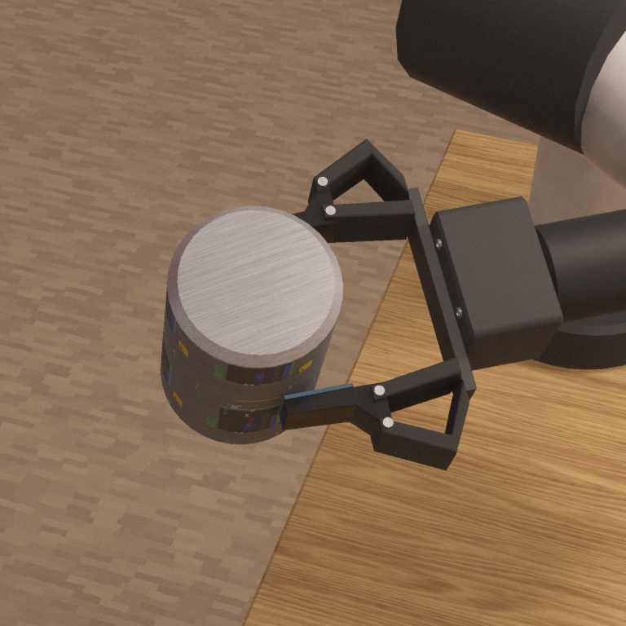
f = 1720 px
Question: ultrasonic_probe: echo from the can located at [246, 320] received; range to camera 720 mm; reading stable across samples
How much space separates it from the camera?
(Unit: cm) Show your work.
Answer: Distance ~ 72.0 cm, as given
Answer: 72.0 cm
